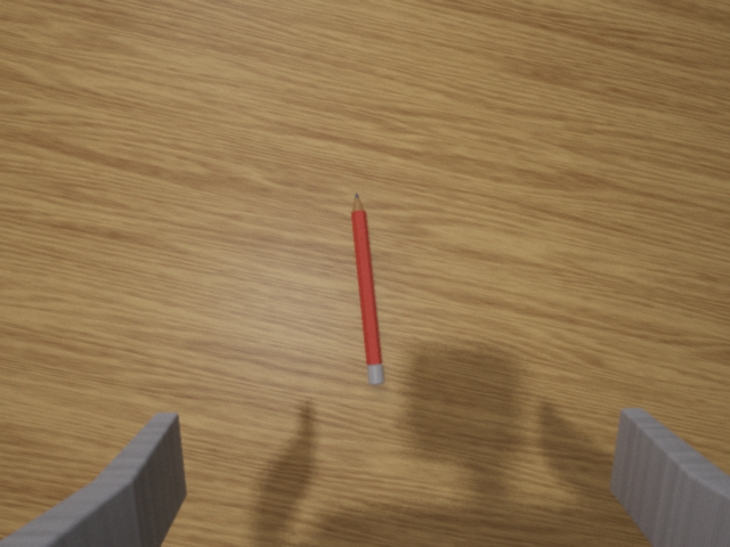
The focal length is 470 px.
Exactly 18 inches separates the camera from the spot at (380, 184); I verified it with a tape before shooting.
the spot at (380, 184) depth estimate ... 18 inches
